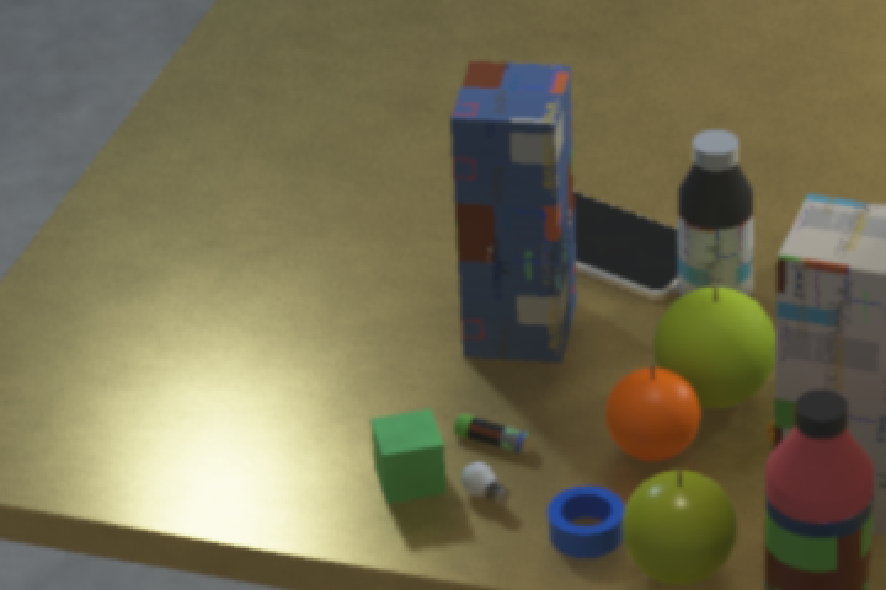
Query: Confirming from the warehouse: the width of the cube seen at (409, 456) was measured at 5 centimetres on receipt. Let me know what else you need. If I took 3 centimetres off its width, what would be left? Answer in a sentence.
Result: Going by the figure you gave, it's 2 centimetres.
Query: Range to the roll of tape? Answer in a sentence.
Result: The depth is 224 centimetres.
